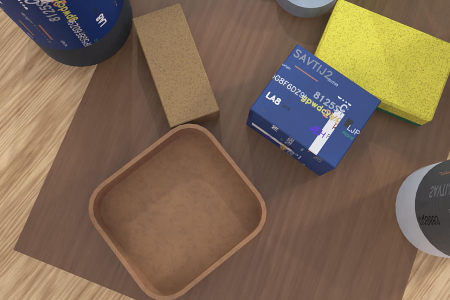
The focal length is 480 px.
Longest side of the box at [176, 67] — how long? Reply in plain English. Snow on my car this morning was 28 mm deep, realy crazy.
99 mm end to end.
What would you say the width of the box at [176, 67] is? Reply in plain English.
41 mm, roughly.
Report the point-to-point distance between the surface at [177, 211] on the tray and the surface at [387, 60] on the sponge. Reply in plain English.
About 211 mm, straight-line.
